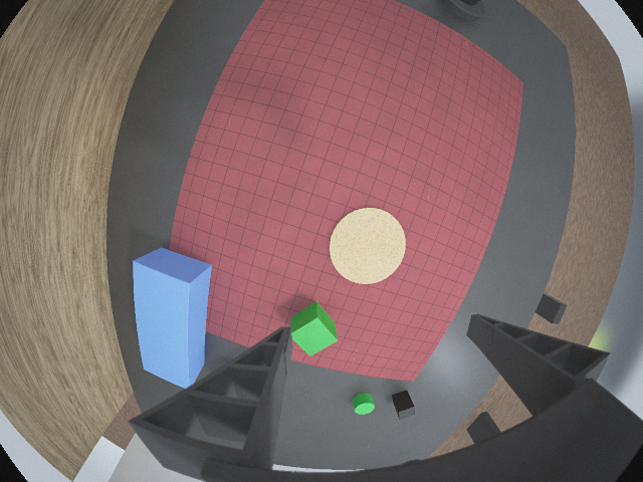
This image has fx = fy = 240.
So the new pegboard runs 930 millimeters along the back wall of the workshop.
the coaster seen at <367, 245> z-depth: 290 millimeters
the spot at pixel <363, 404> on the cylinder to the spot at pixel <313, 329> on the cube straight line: 197 millimeters
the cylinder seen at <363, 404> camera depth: 330 millimeters
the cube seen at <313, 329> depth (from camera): 270 millimeters
